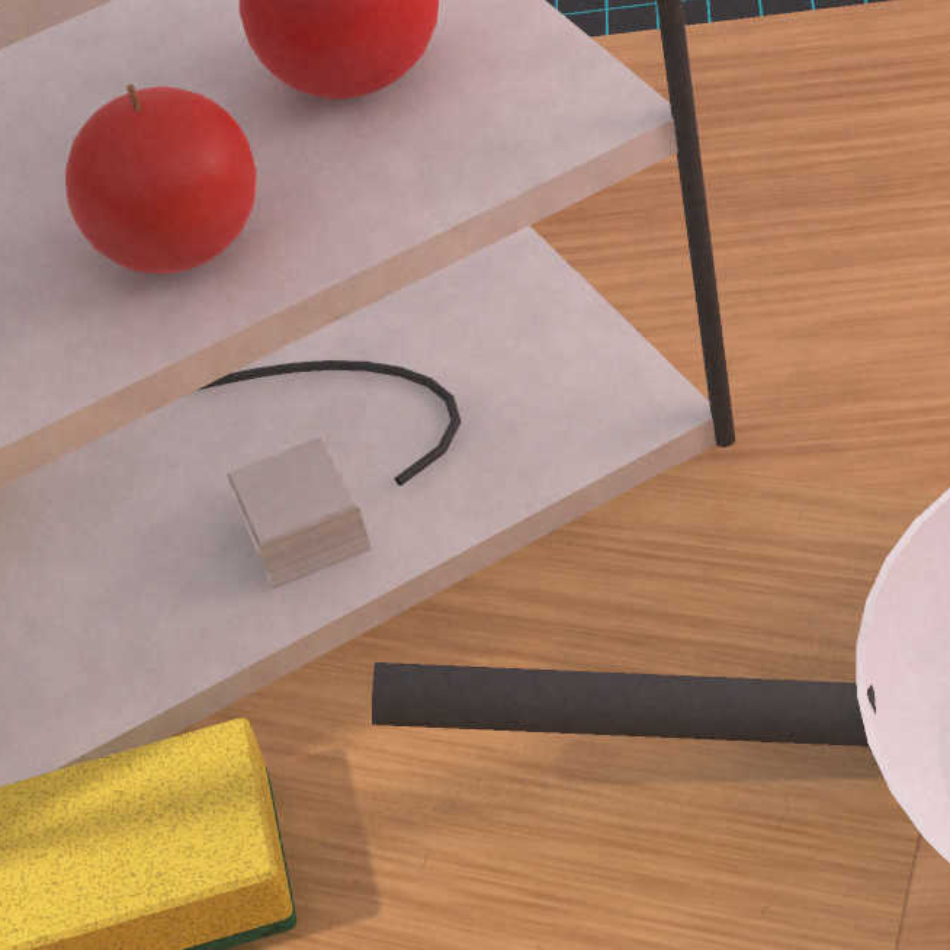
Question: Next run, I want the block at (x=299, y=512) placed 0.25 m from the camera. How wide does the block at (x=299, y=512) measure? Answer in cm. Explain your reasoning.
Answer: Depth ≈ 85.6 cm
Edges: (249, 531), (350, 491)
Size in pixels = √((350 - 249)² + (531 - 491)²) = 109 px
Focal length ≈ 2160 px
Physical size = depth × size in pixels / focal length = 85.6 × 109 / 2160 = 4.3 cm
